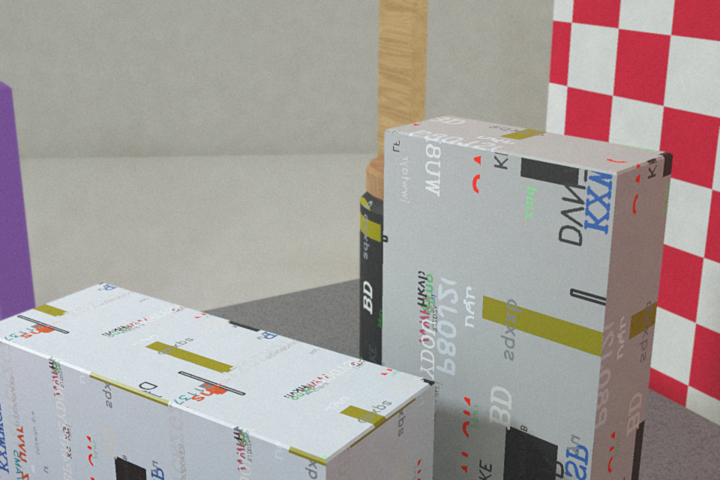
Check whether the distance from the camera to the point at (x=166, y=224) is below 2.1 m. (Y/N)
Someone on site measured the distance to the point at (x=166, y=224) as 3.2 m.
N

